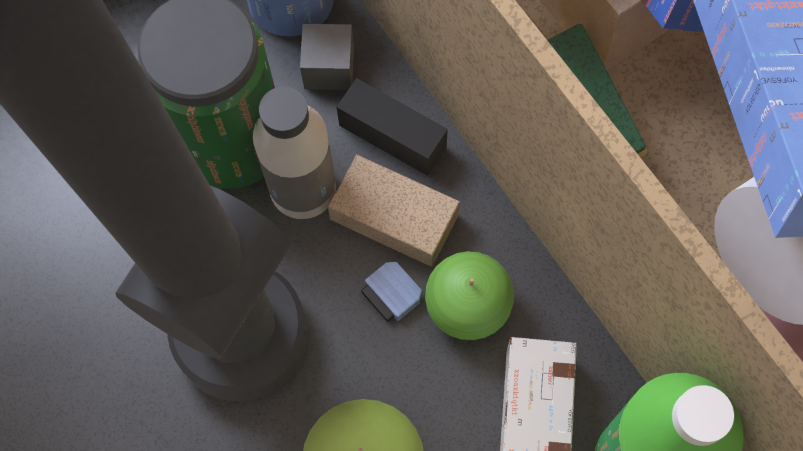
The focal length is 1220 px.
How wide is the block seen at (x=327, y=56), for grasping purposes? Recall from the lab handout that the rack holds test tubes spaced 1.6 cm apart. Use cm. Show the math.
Depth ≈ 87.9 cm
Endpoints: (300, 56), (353, 57)
Size in the image = √((353 - 300)² + (57 - 56)²) = 53 px
Actual size = depth · size in the image / focal length = 87.9 · 53 / 1220 = 3.8 cm
